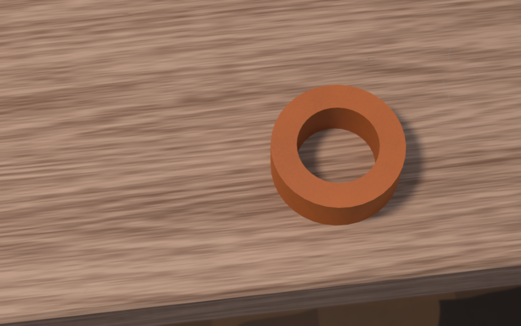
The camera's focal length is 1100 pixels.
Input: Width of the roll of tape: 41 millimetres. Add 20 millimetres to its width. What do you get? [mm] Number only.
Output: 61
